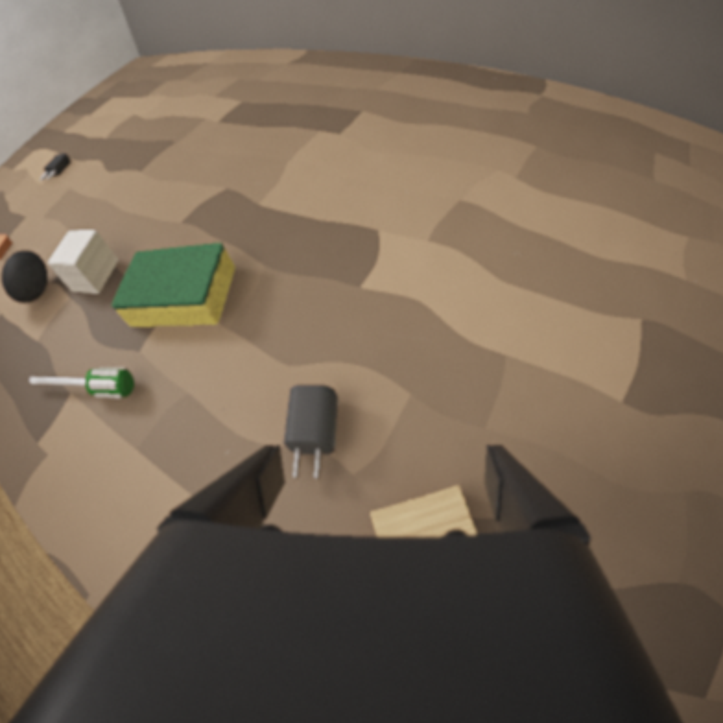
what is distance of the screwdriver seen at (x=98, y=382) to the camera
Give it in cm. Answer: The depth is 29.6 centimeters.
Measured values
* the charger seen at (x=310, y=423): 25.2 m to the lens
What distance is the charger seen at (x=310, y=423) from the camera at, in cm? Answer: Roughly 25.2 centimeters. The 25.2 m figure must have the wrong number or unit.
